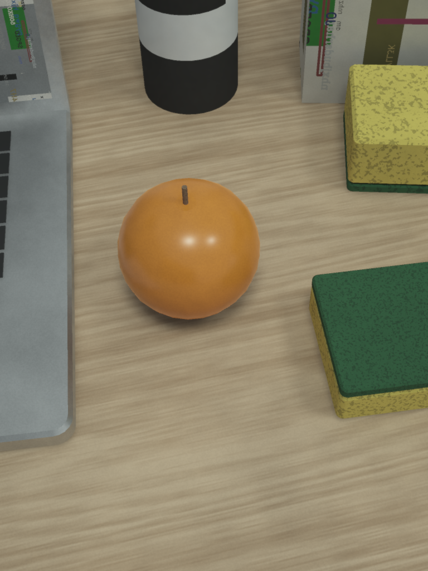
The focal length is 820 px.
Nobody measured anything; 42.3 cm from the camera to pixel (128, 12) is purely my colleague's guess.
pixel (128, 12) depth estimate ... 57.6 cm
